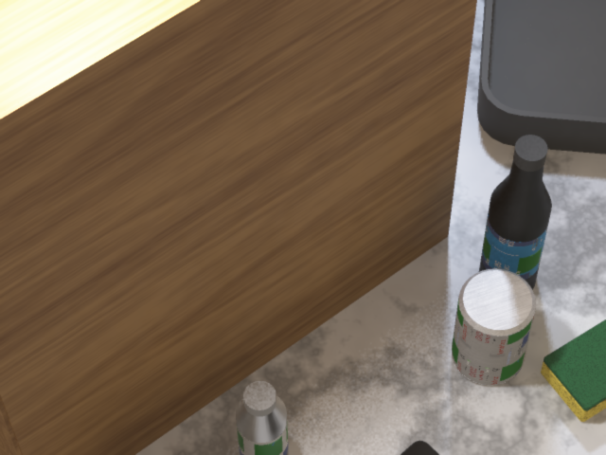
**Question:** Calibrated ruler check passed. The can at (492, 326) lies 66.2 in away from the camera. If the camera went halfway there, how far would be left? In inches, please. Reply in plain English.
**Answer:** That would be 33.1 in.

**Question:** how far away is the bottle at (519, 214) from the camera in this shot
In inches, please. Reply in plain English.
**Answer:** Seen from the camera, the bottle at (519, 214) lies at a depth of 66.8 in.

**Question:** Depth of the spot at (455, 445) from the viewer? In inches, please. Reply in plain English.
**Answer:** The distance from the camera to the spot at (455, 445) is 68.6 in.

